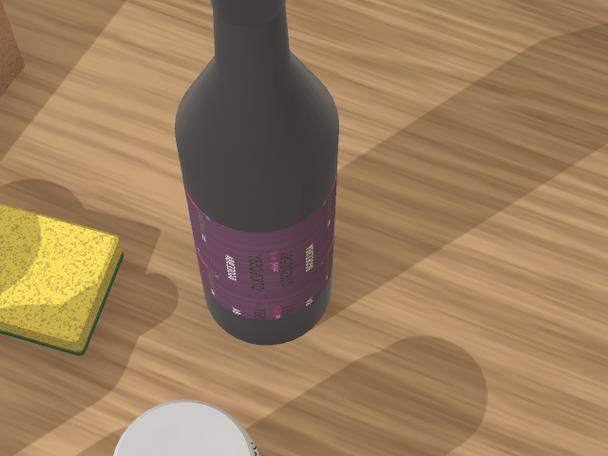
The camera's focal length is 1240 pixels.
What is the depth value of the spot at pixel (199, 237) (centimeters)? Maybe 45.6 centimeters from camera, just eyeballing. About 63 cm.
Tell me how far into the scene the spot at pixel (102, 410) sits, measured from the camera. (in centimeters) About 70.4 cm.
